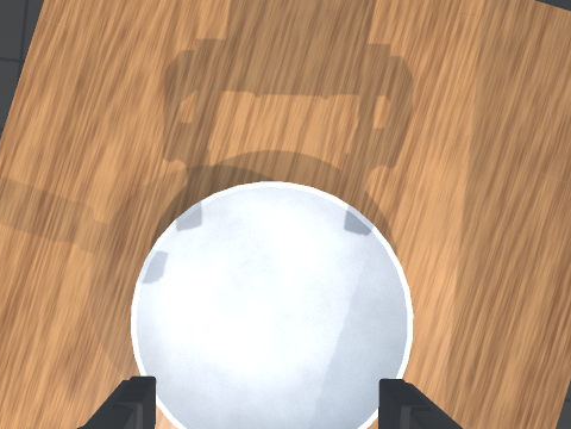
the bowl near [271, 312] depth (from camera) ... 27 cm
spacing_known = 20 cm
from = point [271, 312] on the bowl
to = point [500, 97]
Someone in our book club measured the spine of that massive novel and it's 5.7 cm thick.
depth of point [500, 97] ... 29 cm
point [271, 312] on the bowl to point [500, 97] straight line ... 20 cm
